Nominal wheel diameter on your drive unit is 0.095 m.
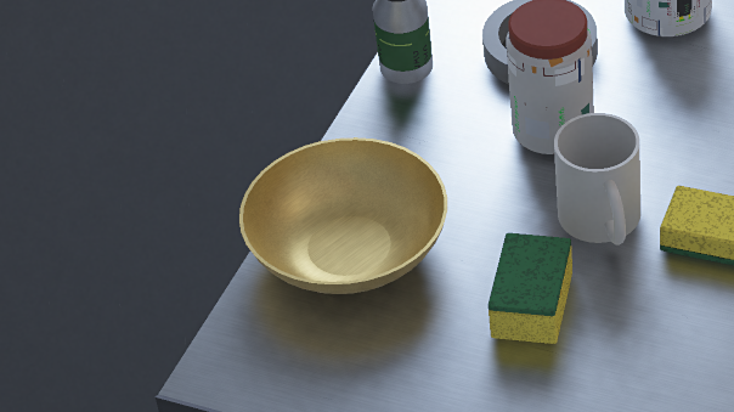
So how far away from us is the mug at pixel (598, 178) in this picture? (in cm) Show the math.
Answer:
Real span: about 10.9 cm
Opposite edges: (596, 113), (598, 242)
Span in pixels = sqrt((598 - 596)^2 + (242 - 113)^2) = 129 px
Focal length: about 2360 px
Distance from the camera = focal length * real span / span in pixels = 2360 * 10.9 / 129 = 199.4 cm
